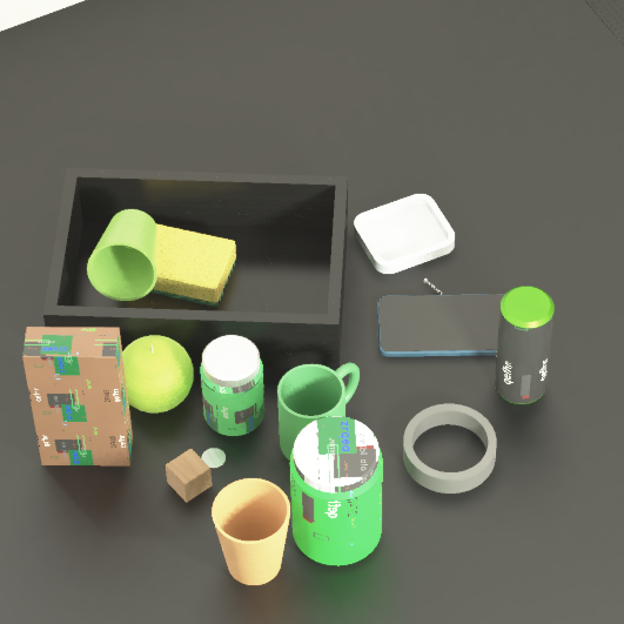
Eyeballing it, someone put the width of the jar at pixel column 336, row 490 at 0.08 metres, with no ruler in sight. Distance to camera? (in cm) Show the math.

Physical size: about 8.4 cm
Endpoints: (292, 490), (381, 490)
Apparent size = 381 - 292 = 89 px
Focal length: about 2370 px
Depth = focal length * physical size / apparent size = 2370 * 8.4 / 89 = 223.7 cm
